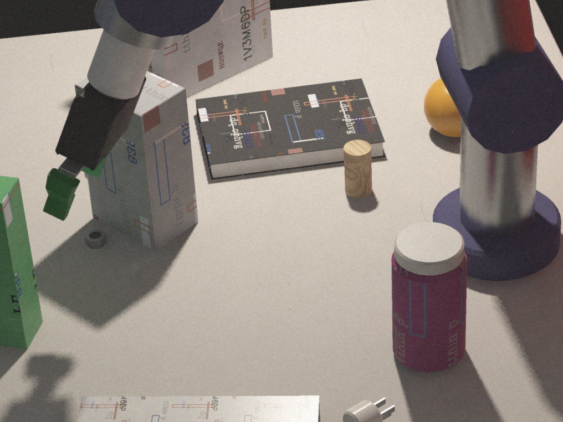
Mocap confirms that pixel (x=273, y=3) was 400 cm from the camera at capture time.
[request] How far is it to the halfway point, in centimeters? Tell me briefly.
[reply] Going by the figure you gave, it's 200 cm.
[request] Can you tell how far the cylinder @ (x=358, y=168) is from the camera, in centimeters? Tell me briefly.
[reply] Depth: 184 cm.
